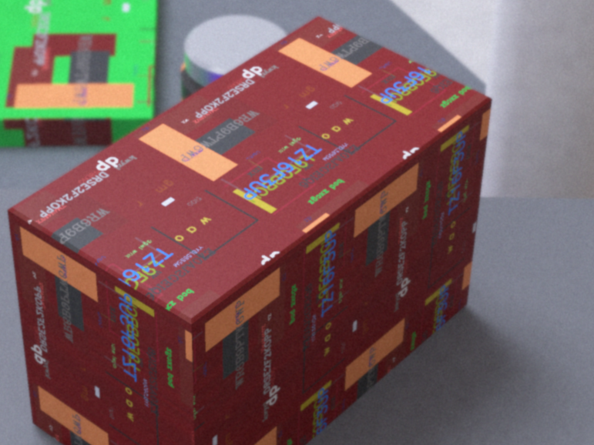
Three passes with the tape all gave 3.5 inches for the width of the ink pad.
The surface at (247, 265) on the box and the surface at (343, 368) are 2.7 inches apart.
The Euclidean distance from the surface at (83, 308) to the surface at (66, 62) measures 25.7 inches.
